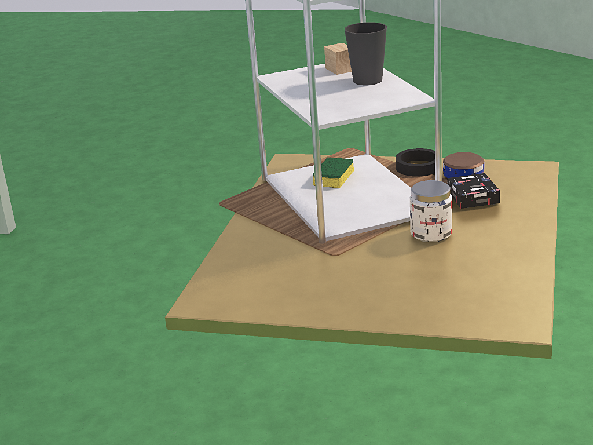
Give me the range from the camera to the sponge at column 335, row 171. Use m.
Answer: 2.05 m.
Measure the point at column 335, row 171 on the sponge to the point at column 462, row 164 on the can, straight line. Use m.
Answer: 0.26 m.
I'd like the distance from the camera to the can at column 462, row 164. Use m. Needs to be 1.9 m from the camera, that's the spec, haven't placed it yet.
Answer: 2.04 m.
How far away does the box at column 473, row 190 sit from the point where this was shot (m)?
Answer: 1.94 m.
